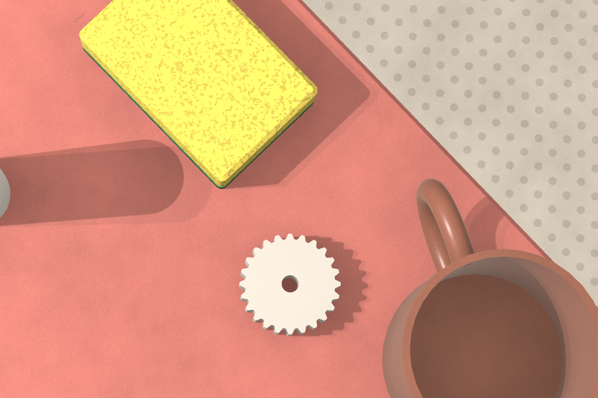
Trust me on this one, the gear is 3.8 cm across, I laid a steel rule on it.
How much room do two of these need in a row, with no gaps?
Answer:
7.6 cm.
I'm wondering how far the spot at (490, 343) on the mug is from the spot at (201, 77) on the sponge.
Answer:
16.6 cm.
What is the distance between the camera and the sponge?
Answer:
78 cm.
